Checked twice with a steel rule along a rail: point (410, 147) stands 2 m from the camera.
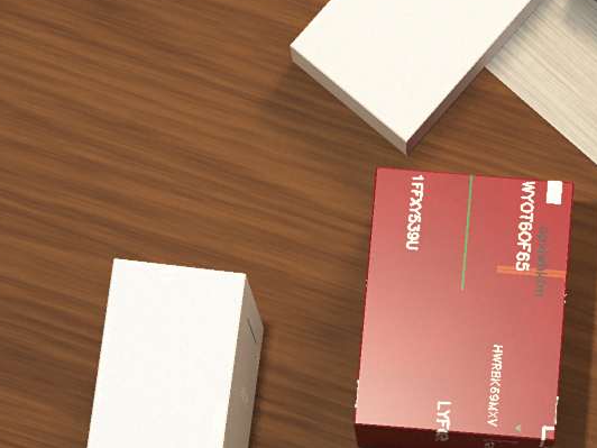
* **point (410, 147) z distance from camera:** 2 m
